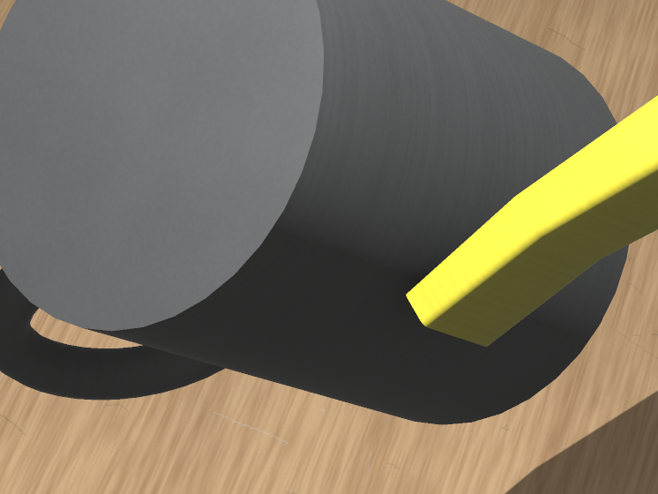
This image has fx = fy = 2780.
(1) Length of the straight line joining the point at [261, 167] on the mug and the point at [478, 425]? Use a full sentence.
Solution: The point at [261, 167] on the mug and the point at [478, 425] are 43.2 cm apart.
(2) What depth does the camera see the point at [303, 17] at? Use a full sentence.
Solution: The camera sees the point at [303, 17] at a depth of 44.2 cm.
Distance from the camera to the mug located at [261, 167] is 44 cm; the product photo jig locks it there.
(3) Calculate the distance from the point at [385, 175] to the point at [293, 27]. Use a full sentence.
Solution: As the crow flies, the point at [385, 175] to the point at [293, 27] is 2.9 cm.
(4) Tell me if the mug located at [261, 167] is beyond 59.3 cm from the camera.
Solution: no
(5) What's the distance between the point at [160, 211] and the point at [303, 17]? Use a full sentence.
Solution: The direct distance between the point at [160, 211] and the point at [303, 17] works out to 4 cm.
